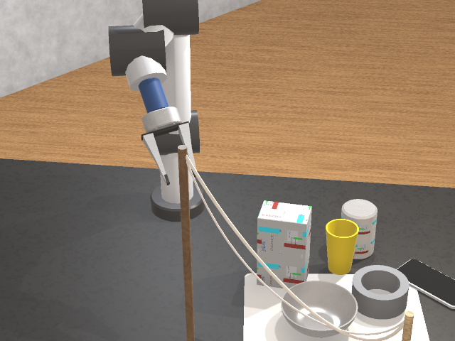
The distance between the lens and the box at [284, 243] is 1.71 m.
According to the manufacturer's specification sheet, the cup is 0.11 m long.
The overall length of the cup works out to 0.11 m.
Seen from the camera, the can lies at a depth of 1.73 m.
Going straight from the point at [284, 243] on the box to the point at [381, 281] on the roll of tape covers 0.21 m.
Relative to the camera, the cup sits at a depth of 1.69 m.
